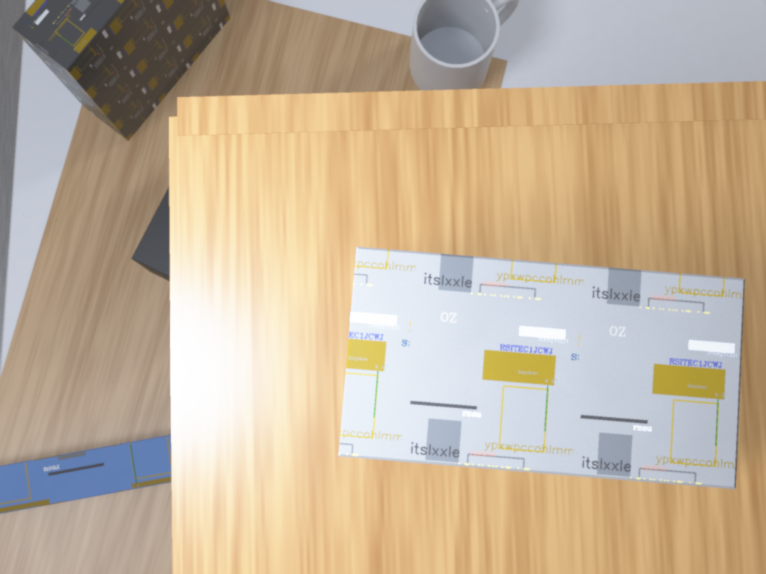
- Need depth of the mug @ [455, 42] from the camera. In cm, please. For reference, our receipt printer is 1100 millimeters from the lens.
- 111.6 cm.
